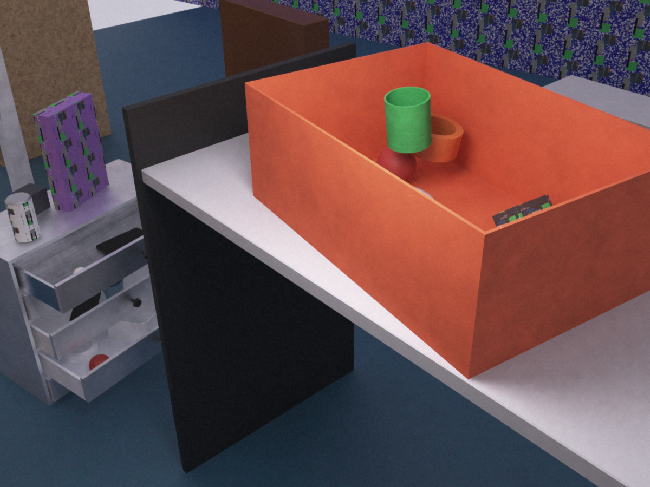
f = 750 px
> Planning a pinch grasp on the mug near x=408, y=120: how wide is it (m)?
about 0.08 m
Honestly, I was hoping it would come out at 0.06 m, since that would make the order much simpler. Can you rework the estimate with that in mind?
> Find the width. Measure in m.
about 0.08 m
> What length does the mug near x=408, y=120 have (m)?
about 0.12 m
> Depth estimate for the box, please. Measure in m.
about 1.22 m
